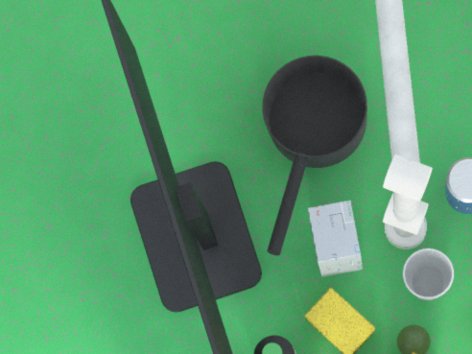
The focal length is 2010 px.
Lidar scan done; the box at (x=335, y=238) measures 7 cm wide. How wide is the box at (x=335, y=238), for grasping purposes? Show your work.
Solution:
Physical size = 7.0 cm (from the question)
So the width is 7.0 cm.
